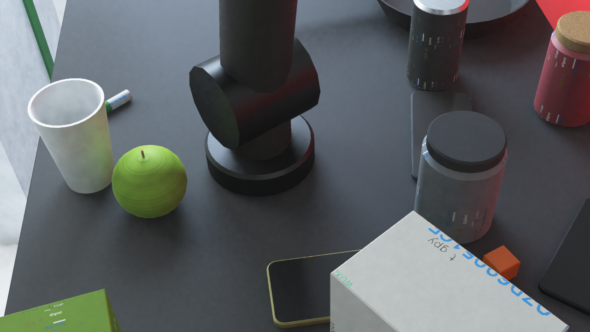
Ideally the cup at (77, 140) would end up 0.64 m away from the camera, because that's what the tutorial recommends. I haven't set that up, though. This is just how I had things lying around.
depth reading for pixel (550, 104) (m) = 0.86
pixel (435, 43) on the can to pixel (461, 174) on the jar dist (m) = 0.25
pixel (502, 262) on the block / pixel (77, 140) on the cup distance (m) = 0.45
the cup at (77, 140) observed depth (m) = 0.76
